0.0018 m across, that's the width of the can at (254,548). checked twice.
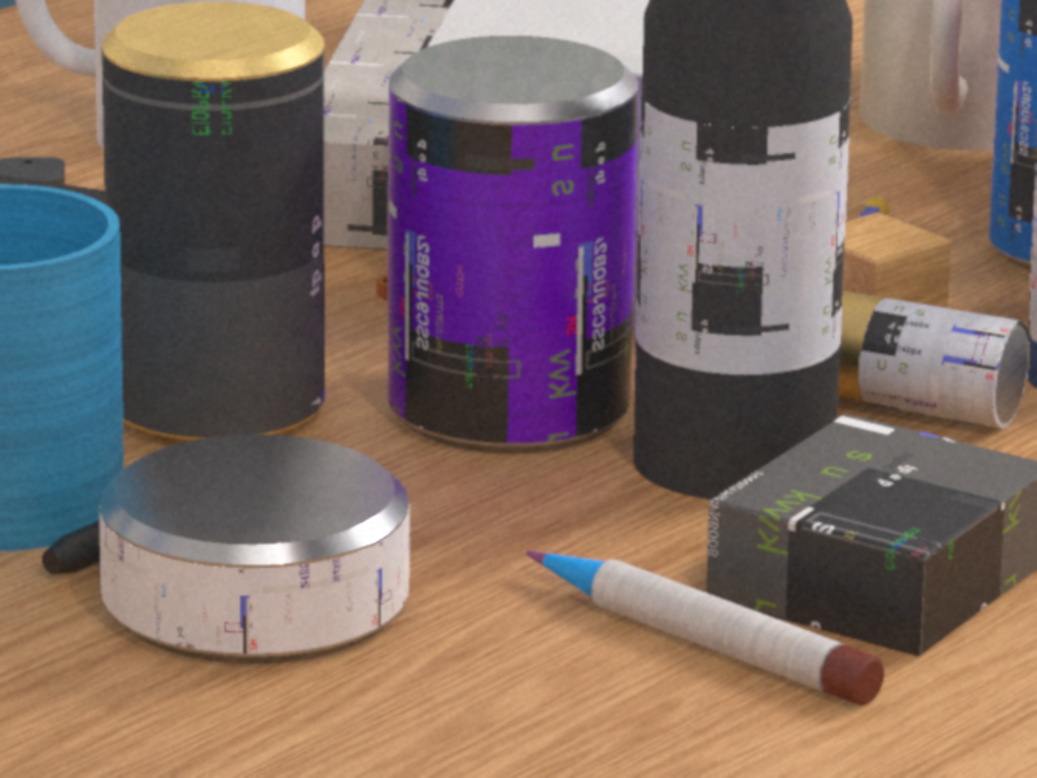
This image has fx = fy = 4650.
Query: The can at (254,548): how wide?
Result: Roughly 0.08 m. The 0.0018 m figure must have the wrong number or unit.
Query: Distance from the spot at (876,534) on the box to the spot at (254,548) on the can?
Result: ~0.17 m
